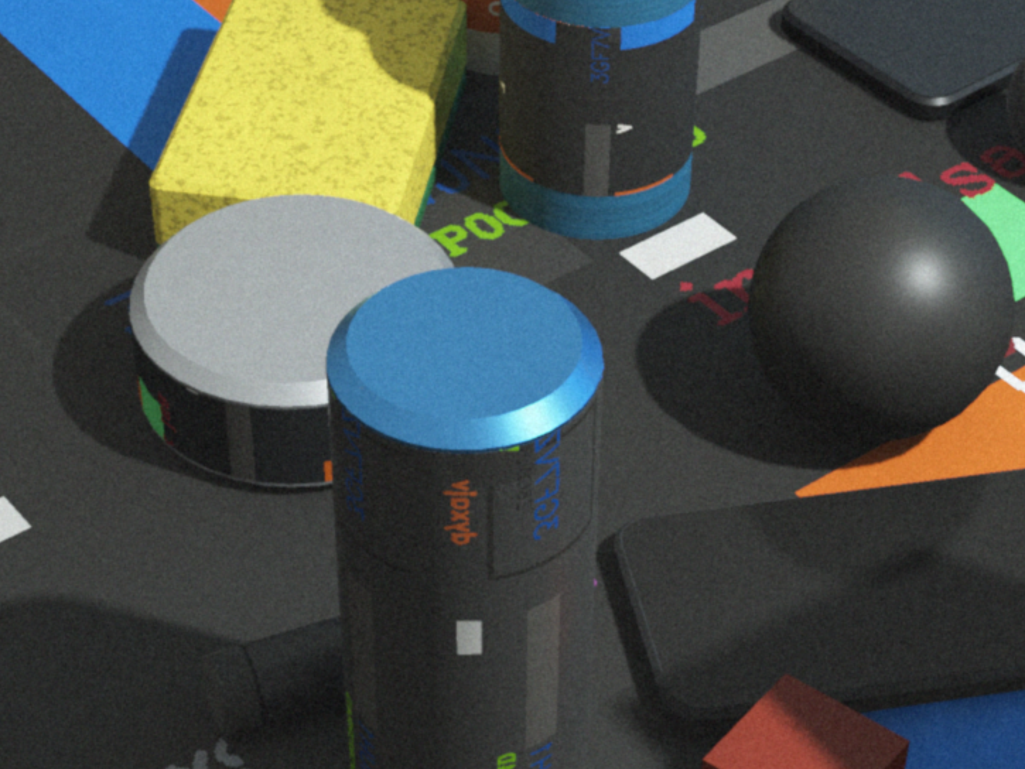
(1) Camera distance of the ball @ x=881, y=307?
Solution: Looks like 24.7 in.
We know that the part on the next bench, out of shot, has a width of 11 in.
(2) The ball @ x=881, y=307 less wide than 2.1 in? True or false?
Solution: false
